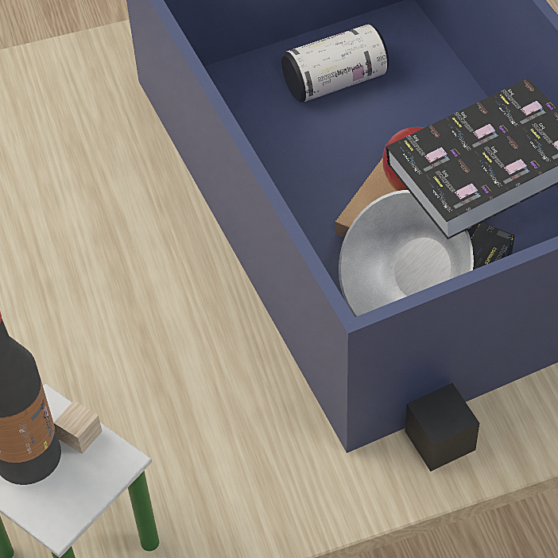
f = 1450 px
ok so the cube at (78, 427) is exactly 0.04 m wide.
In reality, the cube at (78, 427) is 0.04 m wide.
